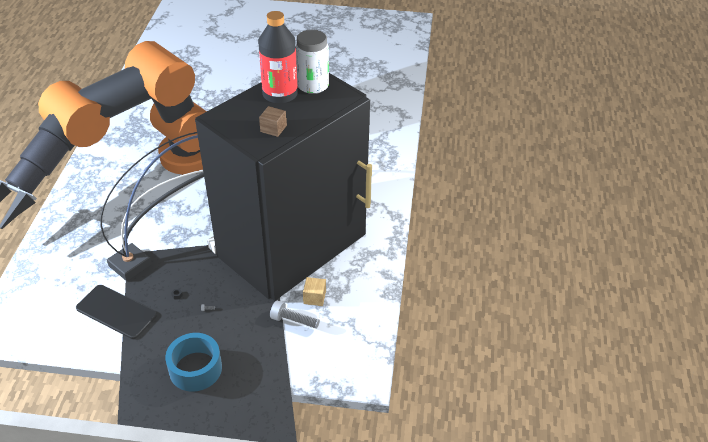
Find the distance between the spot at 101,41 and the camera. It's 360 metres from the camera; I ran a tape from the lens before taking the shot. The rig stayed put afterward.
It looks closer to 3.56 metres, so I'd double-check that 360 metres.

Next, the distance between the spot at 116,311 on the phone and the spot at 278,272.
about 0.33 metres

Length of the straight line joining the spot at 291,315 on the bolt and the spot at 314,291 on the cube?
about 0.07 metres

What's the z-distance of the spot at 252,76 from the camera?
about 2.18 metres

